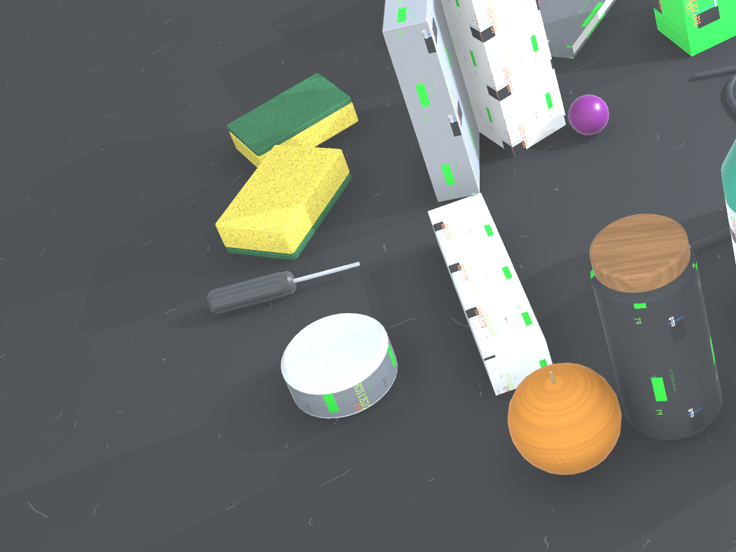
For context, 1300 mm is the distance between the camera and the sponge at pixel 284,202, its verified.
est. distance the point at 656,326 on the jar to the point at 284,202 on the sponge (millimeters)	457
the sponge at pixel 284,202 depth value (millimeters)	1300
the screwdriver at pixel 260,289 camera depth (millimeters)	1246
